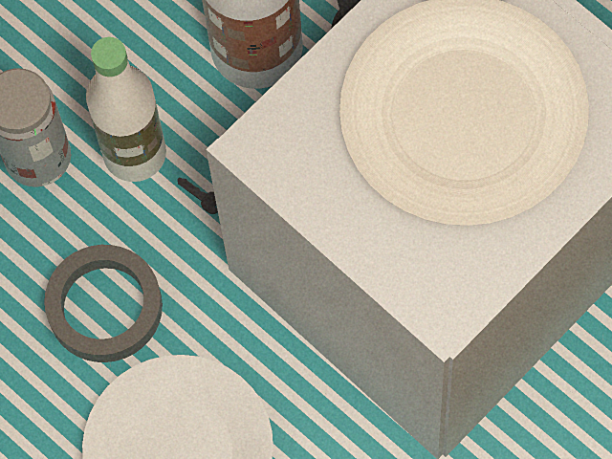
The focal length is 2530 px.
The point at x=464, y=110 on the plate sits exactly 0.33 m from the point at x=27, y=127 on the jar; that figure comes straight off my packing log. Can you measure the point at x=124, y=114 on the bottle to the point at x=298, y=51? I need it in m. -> around 0.18 m
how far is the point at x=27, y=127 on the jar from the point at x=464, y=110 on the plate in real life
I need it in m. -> 0.33 m
